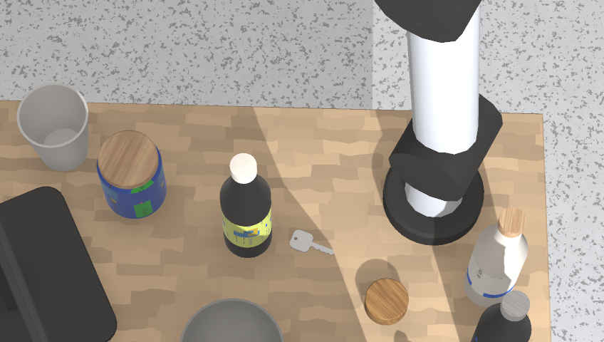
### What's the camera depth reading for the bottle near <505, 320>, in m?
1.7

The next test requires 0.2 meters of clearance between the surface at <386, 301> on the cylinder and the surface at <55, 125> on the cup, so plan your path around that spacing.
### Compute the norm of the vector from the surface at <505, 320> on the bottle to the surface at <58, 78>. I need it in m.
1.5

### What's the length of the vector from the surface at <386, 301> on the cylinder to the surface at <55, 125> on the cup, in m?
0.5

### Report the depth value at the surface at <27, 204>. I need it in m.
2

